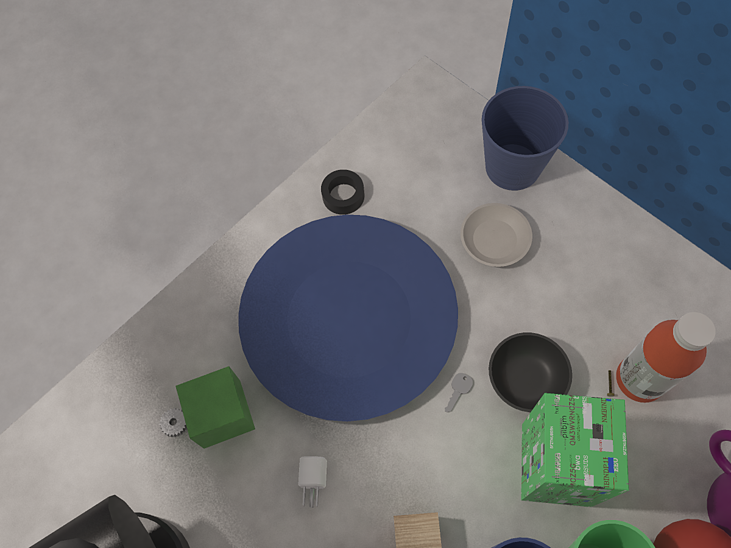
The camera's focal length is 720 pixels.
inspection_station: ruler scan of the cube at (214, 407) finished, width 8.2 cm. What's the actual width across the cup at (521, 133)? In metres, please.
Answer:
0.121 metres
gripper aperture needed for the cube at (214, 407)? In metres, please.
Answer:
0.082 metres
